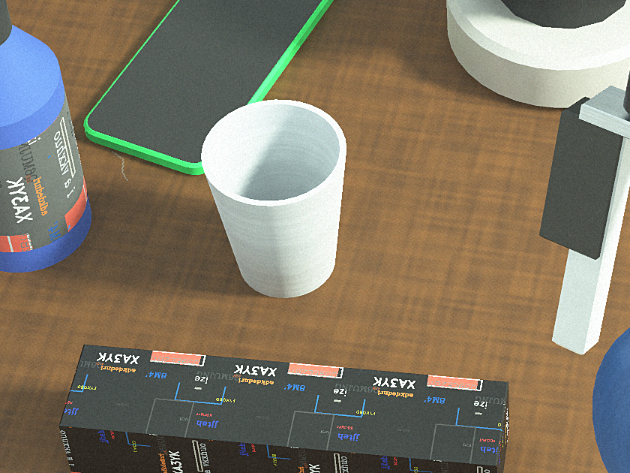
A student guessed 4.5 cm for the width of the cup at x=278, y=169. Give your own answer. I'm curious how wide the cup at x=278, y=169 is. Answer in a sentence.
I'd put it at 6 cm.
